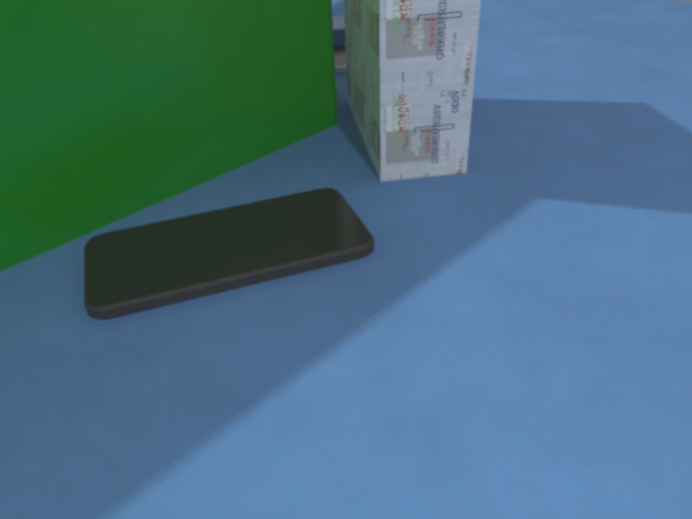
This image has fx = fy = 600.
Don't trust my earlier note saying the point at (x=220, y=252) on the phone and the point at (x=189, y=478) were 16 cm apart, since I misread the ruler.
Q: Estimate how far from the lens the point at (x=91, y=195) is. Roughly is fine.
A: Approximately 34 cm.
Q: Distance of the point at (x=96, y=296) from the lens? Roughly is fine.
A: Approximately 28 cm.
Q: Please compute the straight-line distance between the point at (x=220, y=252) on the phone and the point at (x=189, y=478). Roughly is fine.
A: Approximately 13 cm.
